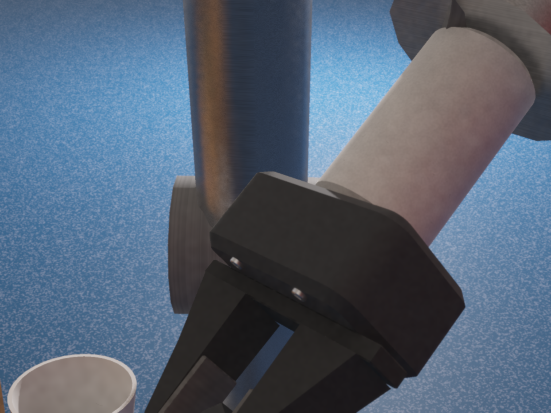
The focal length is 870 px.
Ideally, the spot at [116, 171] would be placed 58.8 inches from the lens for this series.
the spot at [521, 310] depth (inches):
36.3
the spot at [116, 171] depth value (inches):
50.4
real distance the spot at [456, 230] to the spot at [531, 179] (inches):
8.7
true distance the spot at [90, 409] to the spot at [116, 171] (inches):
25.6
